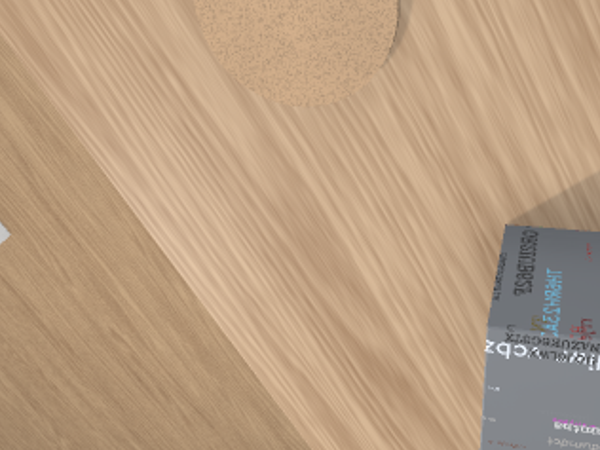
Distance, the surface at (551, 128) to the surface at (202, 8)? 0.18 m.
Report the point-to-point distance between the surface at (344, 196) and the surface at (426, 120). 0.065 m.
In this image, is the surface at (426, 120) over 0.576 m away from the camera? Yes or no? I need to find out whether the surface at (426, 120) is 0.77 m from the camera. No.
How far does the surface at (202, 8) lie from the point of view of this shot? 0.389 m.
